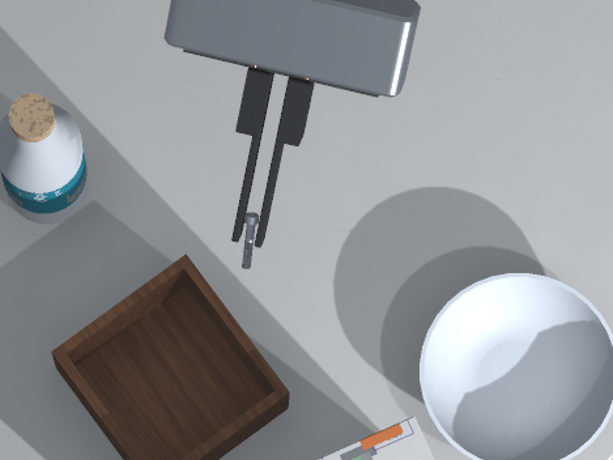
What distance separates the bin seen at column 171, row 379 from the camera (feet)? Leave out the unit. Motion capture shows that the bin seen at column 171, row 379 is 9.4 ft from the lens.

9.4

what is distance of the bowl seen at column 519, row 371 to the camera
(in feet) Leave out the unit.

9.4

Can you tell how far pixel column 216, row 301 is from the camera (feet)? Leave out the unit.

9.2

